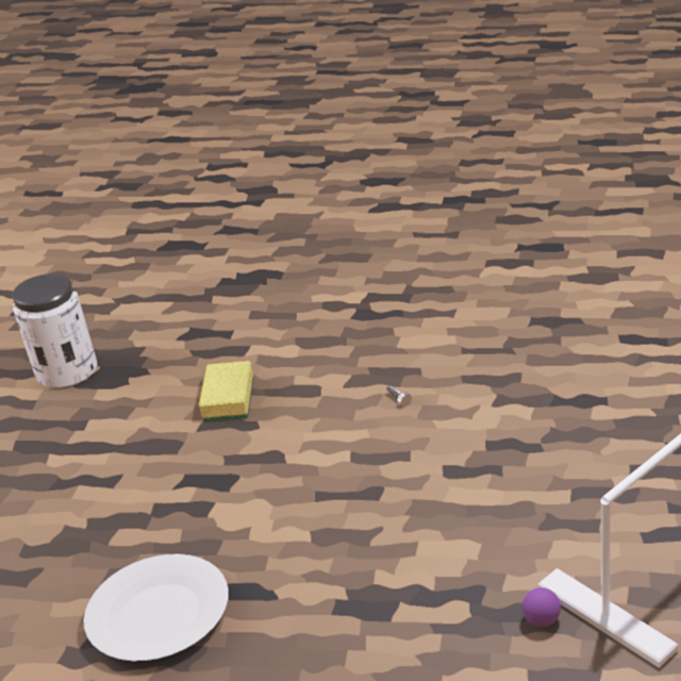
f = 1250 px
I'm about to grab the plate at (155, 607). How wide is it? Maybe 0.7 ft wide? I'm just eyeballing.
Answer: approximately 0.5 ft
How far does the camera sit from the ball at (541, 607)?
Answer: approximately 4.1 ft
